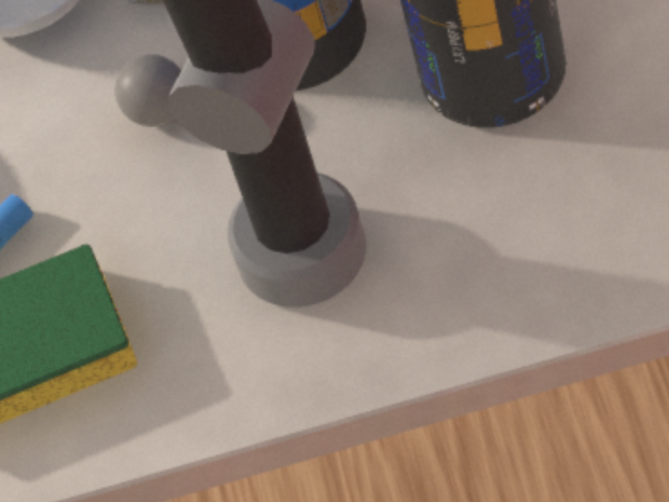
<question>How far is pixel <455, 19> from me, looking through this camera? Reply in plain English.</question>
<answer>Roughly 1.38 m.</answer>
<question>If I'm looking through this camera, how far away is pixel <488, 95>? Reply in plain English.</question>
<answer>Around 1.44 m.</answer>
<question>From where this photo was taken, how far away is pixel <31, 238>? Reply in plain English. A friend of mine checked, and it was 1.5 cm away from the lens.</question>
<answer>That 1.5 cm doesn't fit this picture. I'd estimate 1.48 m.</answer>
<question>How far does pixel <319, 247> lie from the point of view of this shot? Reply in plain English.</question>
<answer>I'd estimate 1.4 m.</answer>
